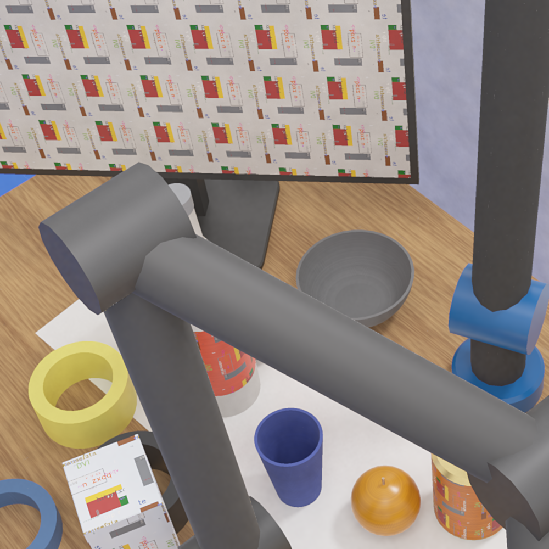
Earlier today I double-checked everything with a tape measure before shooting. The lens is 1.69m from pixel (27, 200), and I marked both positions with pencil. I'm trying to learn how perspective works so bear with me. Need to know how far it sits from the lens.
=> 1.69m
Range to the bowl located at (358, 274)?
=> ~1.52m
